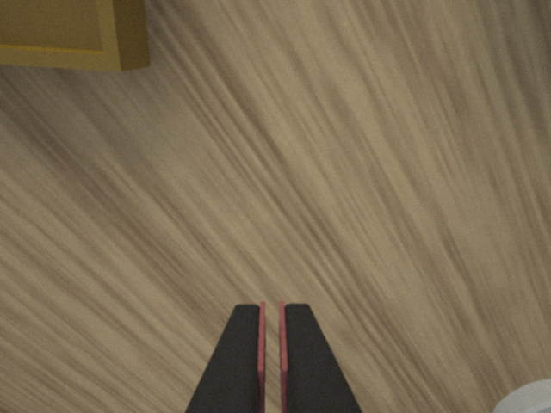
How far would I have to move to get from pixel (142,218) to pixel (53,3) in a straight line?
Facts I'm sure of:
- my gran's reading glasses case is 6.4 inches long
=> 4.7 inches
